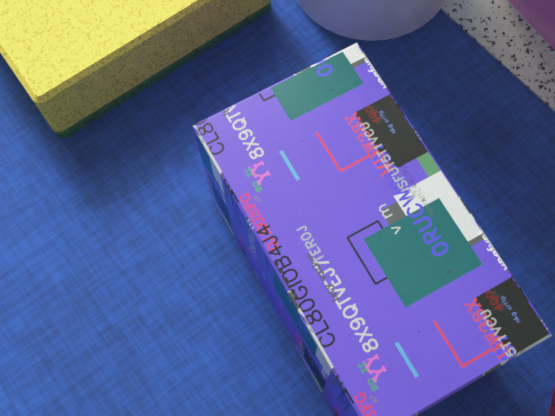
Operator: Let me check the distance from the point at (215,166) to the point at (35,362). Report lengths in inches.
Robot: 4.6 inches
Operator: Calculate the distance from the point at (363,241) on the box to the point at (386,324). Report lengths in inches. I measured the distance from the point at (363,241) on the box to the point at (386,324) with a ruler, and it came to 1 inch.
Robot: 1 inch
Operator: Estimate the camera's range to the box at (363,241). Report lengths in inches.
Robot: 9.5 inches
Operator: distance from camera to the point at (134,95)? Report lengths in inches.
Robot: 13.1 inches
